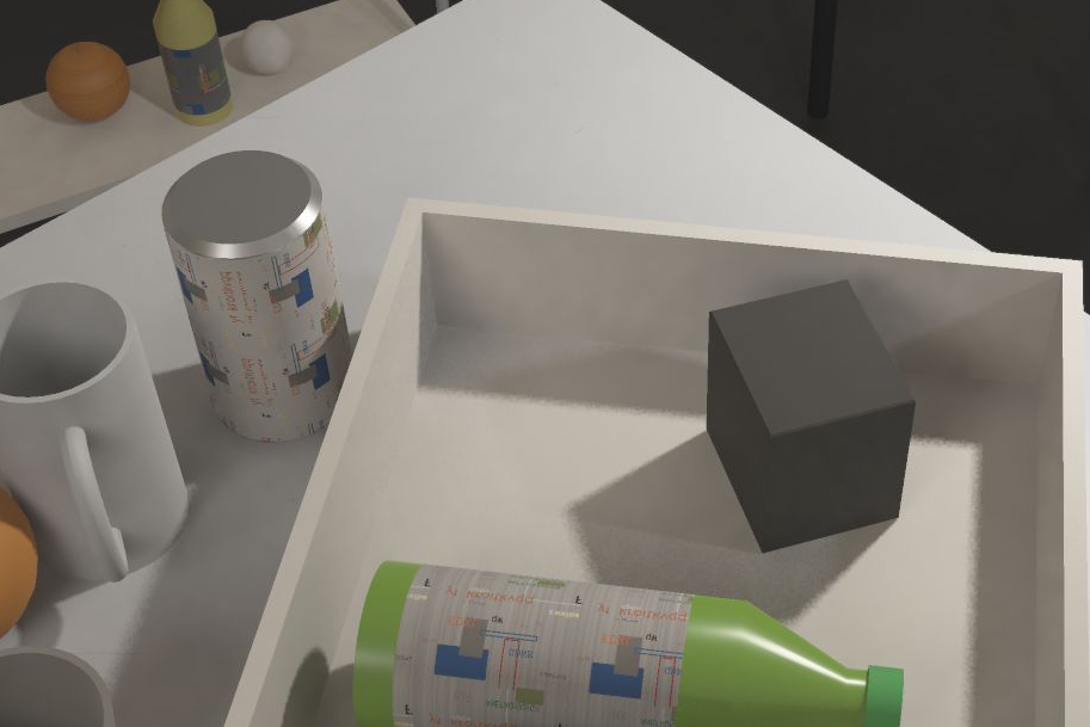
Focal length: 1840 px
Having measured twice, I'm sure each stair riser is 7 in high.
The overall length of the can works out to 5.2 in.
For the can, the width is 2.5 in.
